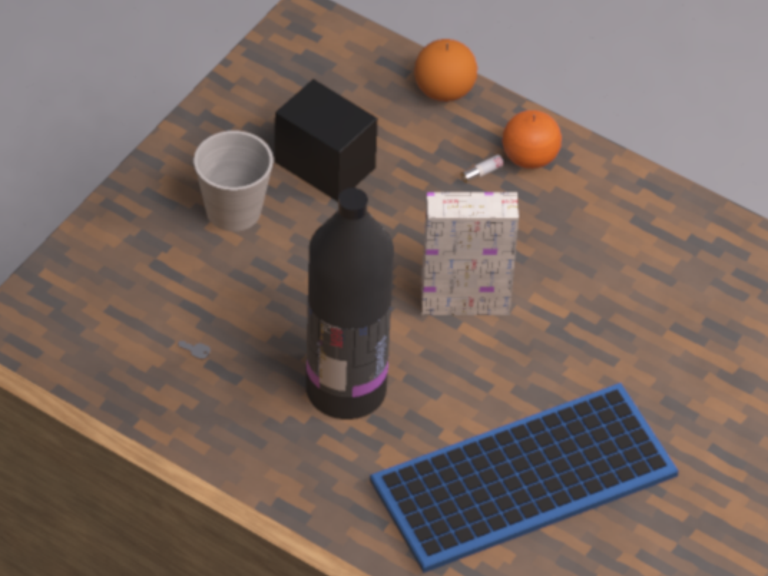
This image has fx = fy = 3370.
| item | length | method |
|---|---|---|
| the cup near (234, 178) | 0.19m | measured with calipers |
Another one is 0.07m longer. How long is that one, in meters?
0.26m.
